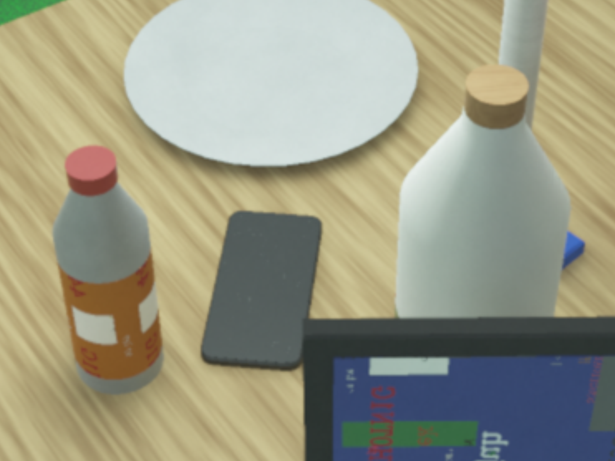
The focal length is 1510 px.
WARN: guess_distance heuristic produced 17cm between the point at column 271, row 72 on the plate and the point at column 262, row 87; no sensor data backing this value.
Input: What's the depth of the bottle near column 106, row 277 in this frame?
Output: 91cm
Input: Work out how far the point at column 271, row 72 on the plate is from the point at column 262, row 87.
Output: 2cm
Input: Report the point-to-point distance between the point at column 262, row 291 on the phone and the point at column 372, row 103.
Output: 21cm
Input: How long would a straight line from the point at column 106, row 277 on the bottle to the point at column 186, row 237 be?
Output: 18cm
